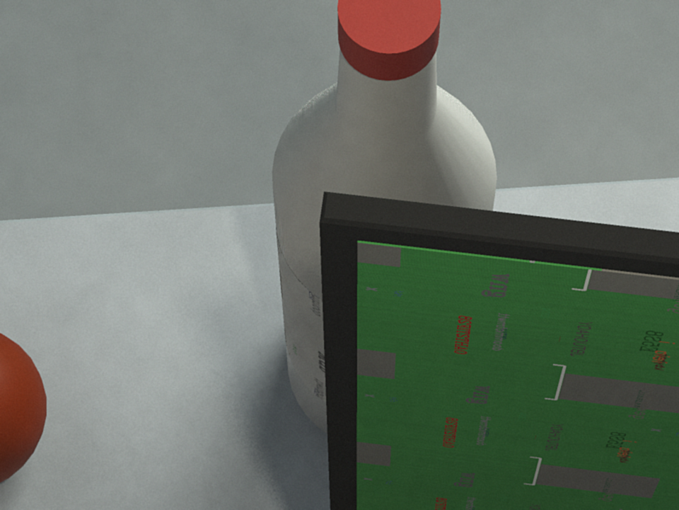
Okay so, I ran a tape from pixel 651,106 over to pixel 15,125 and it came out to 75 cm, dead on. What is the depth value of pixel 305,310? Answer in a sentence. The depth is 101.7 cm.
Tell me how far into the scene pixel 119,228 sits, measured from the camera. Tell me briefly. 121.3 cm.
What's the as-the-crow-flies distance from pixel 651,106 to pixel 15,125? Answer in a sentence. The stated value is 75 cm.
